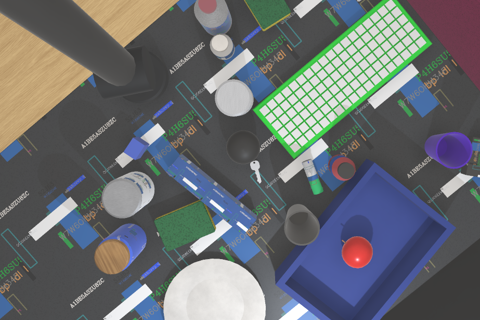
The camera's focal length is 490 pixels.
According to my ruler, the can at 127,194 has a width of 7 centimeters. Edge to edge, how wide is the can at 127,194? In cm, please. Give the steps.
Physical span ≈ 7.0 cm (from the question)
Answer: 7.0 cm
